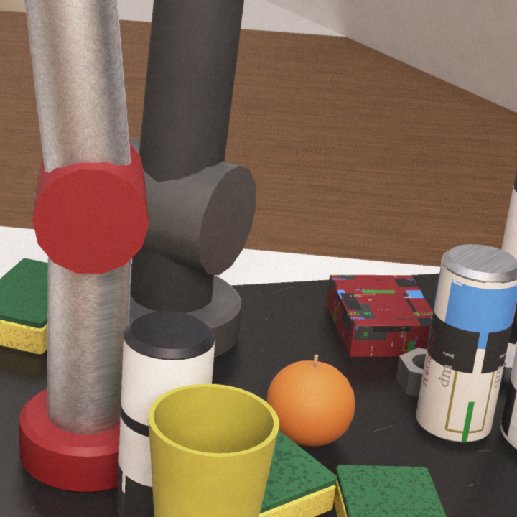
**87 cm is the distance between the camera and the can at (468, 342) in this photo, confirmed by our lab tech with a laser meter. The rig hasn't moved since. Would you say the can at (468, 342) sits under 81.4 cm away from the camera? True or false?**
False

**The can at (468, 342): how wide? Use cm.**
~5.7 cm

